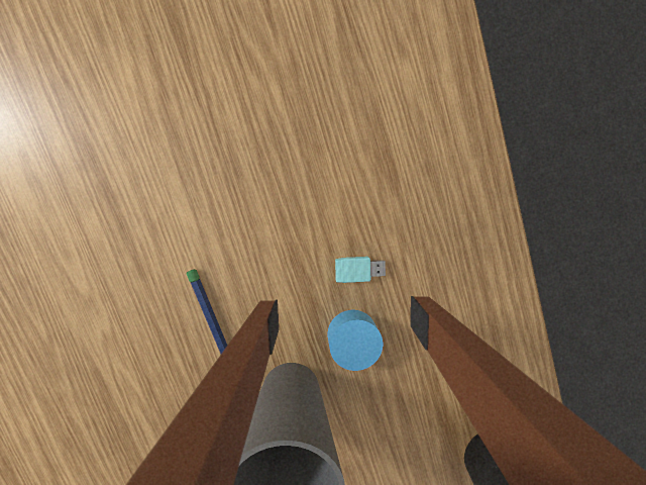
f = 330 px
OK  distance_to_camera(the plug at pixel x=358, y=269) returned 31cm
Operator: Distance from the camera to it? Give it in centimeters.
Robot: 31 centimeters
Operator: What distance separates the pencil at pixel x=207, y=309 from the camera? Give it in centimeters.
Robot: about 30.8 centimeters
